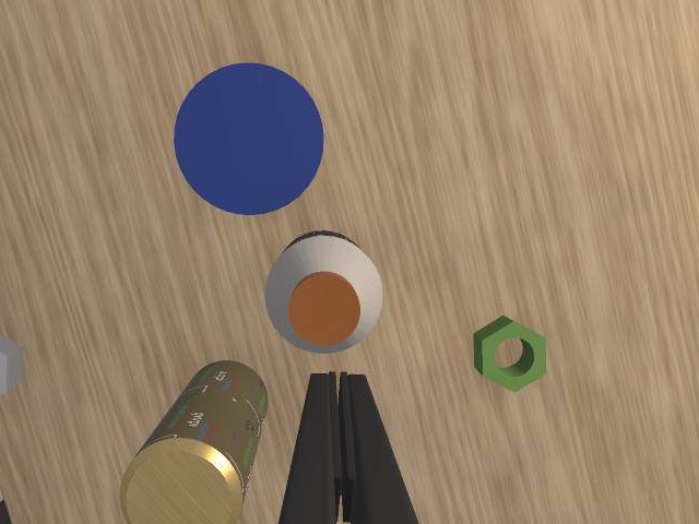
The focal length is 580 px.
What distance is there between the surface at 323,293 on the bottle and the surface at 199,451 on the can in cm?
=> It comes to 8.5 cm.
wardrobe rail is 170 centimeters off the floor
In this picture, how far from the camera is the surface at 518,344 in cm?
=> Depth: 38.1 cm.
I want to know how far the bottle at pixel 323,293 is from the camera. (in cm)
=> Approximately 24.1 cm.
